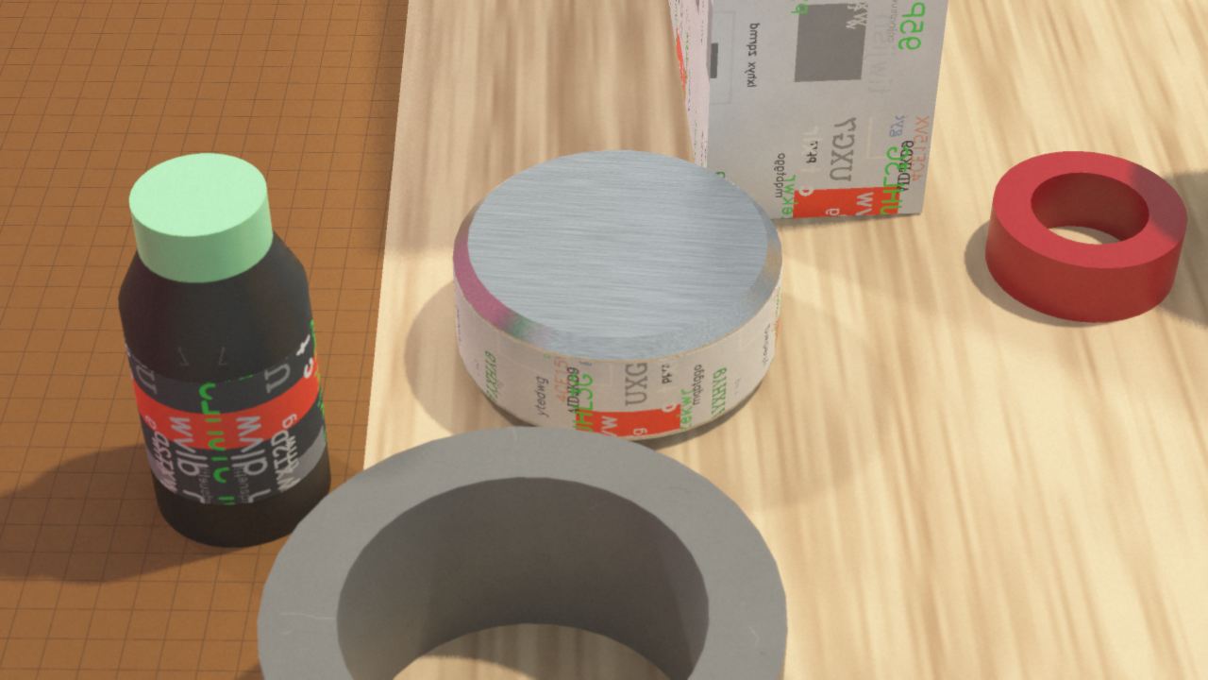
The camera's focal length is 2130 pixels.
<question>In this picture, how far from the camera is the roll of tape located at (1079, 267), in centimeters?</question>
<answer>about 56.4cm</answer>
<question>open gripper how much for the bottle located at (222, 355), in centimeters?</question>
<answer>about 4.2cm</answer>
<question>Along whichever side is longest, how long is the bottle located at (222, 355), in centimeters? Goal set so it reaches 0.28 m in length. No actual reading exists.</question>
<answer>about 9.7cm</answer>
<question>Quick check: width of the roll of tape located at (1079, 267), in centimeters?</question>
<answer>about 5.1cm</answer>
